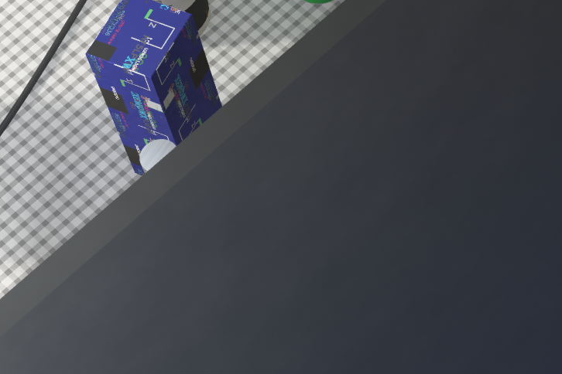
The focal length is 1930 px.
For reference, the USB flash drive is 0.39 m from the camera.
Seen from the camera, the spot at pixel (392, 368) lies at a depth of 1.59 m.
